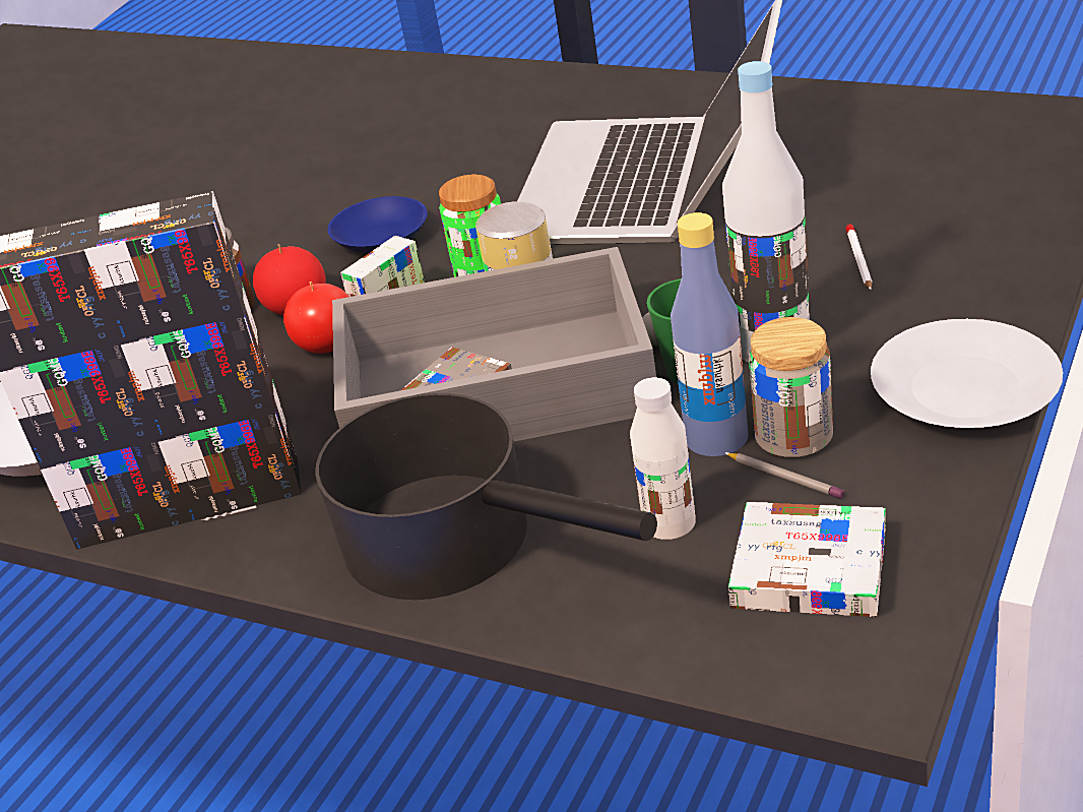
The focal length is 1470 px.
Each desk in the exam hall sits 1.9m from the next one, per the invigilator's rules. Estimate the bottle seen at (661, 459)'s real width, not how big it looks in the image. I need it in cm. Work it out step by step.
Depth ≈ 123.2 cm
Endpoints: (634, 461), (687, 455)
Size in pixels = sqrt((687 - 634)^2 + (461 - 455)^2) = 53 px
Physical size = depth * size in pixels / focal length = 123.2 * 53 / 1470 = 4.4 cm
